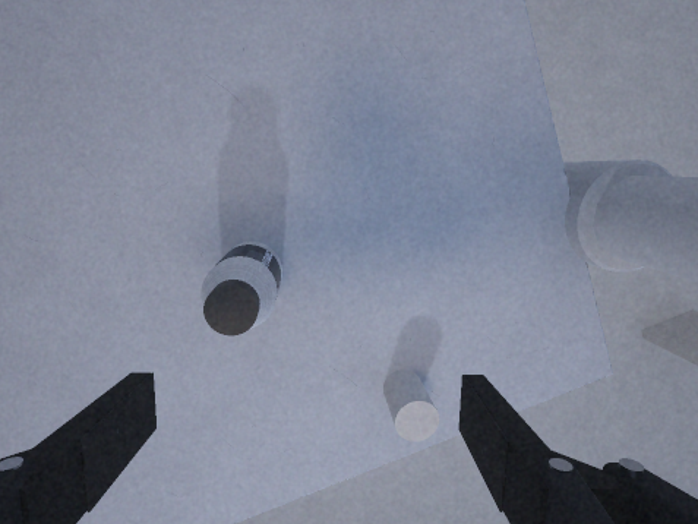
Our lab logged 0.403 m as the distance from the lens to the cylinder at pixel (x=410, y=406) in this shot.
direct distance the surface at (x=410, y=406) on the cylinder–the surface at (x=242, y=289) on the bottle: 0.201 m
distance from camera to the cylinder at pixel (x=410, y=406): 0.403 m
